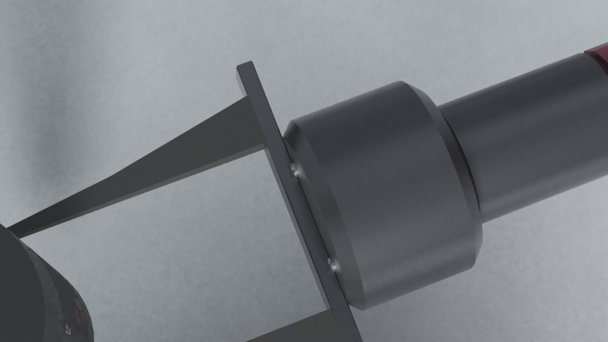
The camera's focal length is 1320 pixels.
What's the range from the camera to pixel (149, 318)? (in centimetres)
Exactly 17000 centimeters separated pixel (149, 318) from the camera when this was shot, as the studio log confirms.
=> 17000 centimeters can't be right. It looks like about 61.9 centimeters.
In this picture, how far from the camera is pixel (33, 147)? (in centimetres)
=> 62.6 centimeters
